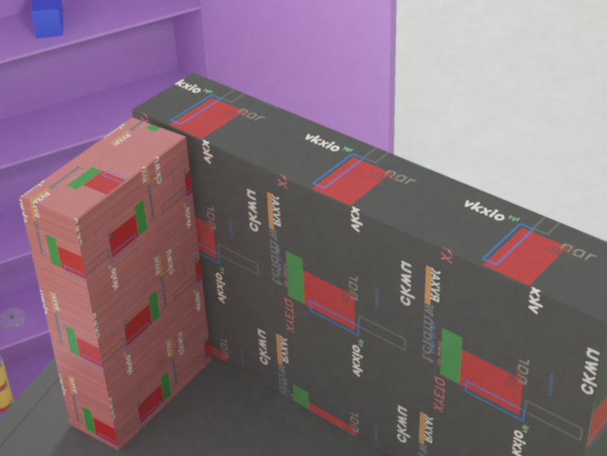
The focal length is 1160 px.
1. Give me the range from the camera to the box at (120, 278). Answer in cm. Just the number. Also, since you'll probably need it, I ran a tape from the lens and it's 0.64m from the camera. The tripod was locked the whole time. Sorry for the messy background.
64
